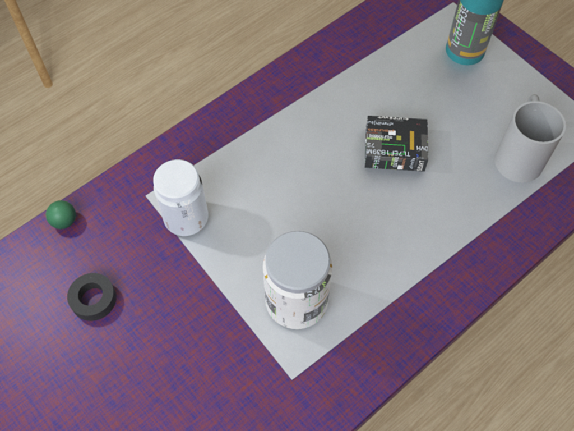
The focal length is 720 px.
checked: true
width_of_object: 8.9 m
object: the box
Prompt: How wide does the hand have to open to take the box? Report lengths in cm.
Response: About 8.9 cm, going by the photo. Is 8.9 m a typo?

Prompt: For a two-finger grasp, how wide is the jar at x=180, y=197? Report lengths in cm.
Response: about 6 cm

